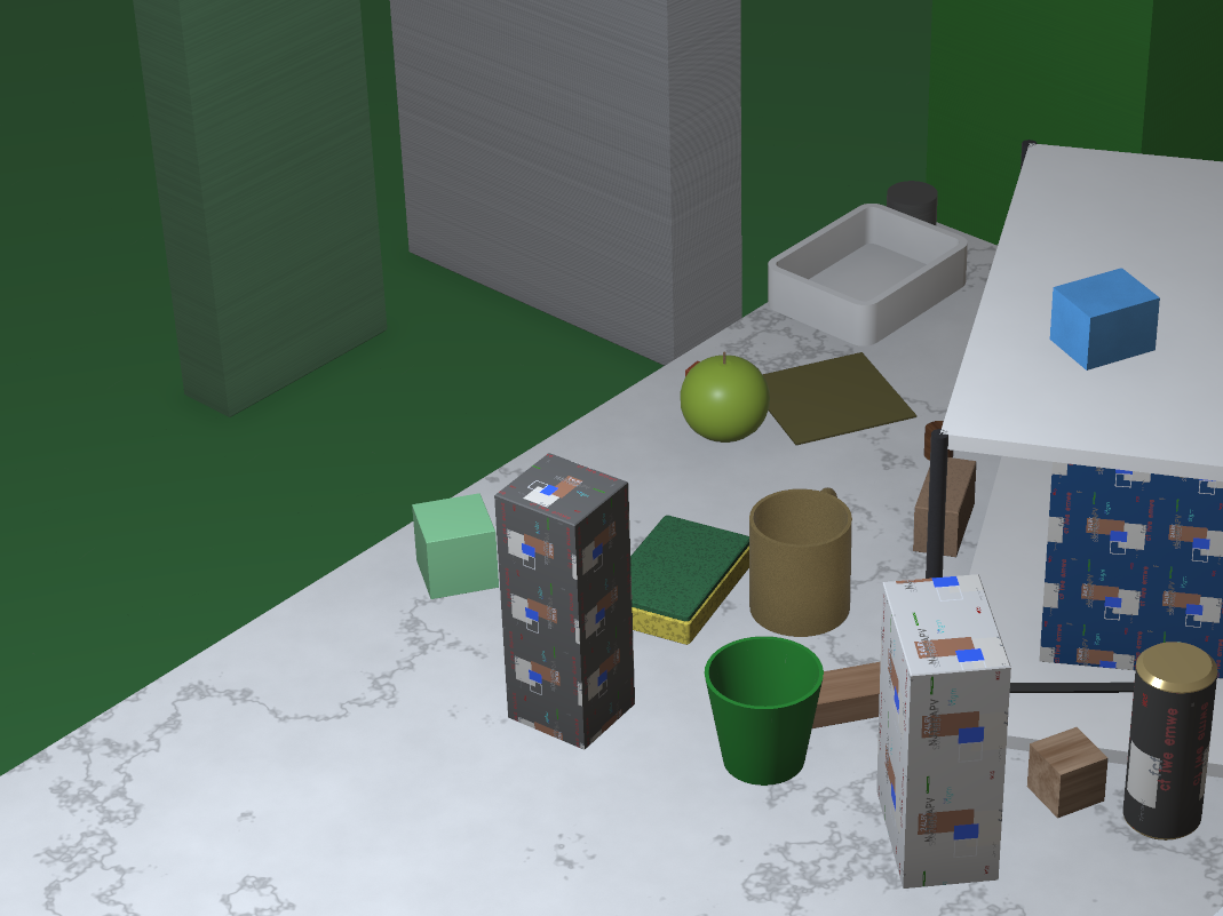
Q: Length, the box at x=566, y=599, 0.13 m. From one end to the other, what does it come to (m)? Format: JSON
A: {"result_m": 0.13}
